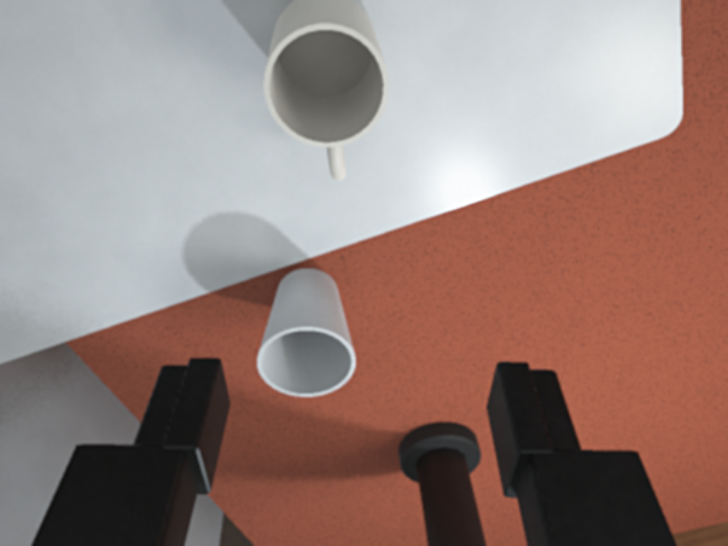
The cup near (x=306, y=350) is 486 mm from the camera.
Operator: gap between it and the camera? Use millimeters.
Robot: 486 mm
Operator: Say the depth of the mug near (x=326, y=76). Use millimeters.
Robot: about 389 mm
